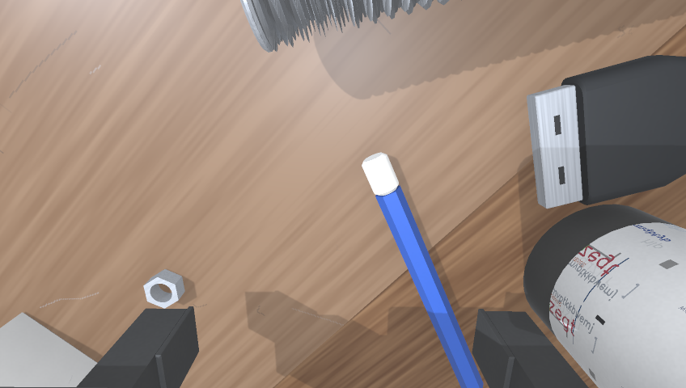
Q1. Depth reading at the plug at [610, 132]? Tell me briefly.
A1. Around 8.8 cm.

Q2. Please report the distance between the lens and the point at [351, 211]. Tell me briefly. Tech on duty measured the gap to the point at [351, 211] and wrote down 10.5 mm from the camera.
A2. 10.5 mm can't be right. It looks like about 10.5 cm.

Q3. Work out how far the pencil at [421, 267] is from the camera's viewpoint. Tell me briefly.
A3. The pencil at [421, 267] sits about 10.3 cm away.

